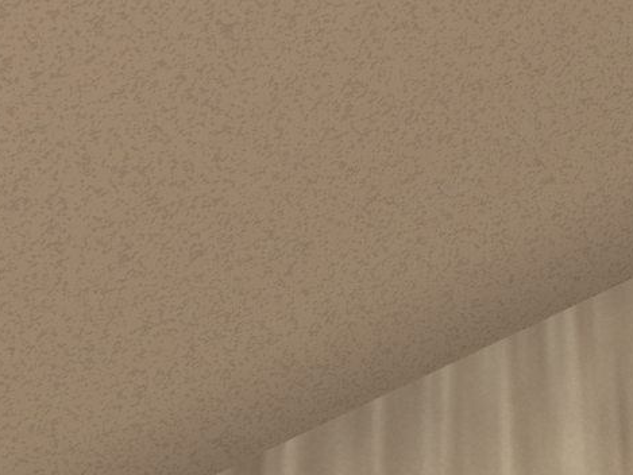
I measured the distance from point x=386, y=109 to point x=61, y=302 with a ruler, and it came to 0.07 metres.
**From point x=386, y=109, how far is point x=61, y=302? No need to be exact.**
0.07 metres

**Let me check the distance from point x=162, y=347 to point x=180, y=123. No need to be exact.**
Approximately 0.06 metres

